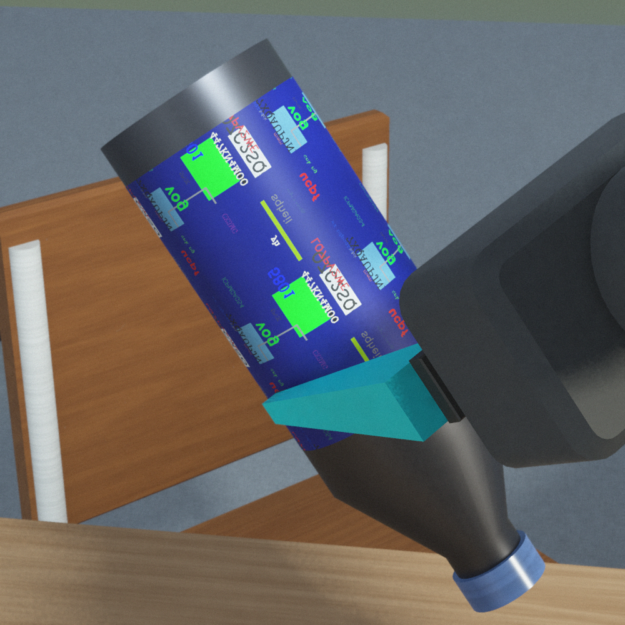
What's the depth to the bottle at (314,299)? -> 0.483m
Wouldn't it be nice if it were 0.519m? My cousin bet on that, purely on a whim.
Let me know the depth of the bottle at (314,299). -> 0.483m
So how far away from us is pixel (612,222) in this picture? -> 0.348m
